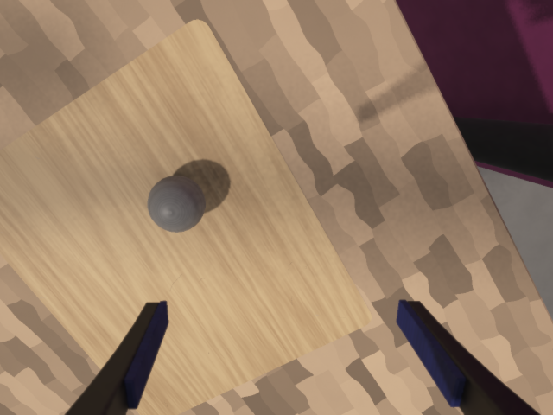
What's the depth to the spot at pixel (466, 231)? Around 280 millimetres.
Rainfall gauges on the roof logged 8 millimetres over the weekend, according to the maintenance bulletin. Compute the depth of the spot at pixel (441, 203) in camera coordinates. Around 272 millimetres.
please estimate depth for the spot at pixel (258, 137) Around 249 millimetres.
